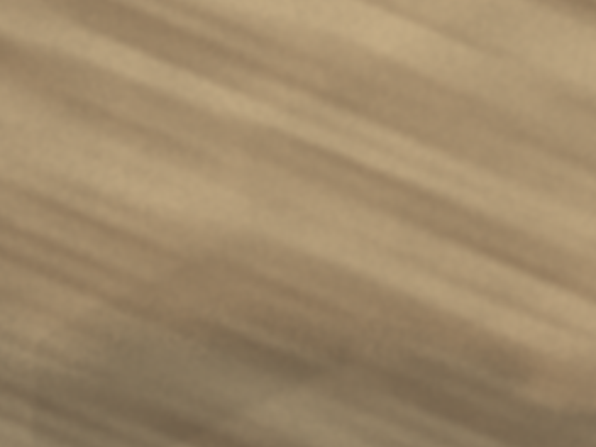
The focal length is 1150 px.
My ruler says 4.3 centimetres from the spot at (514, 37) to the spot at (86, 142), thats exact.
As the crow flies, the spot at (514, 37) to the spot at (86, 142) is 4.3 centimetres.
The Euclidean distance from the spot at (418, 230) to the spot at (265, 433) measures 2.6 centimetres.
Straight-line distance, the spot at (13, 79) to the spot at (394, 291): 4.3 centimetres.
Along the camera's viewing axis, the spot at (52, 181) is 11.7 centimetres out.
